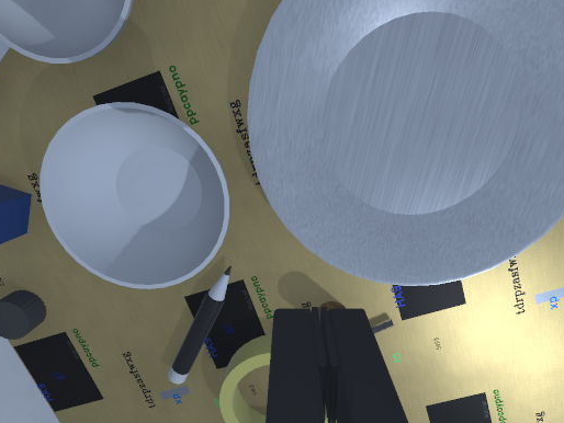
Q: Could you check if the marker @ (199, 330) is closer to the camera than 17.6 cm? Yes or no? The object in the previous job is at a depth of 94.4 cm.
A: No
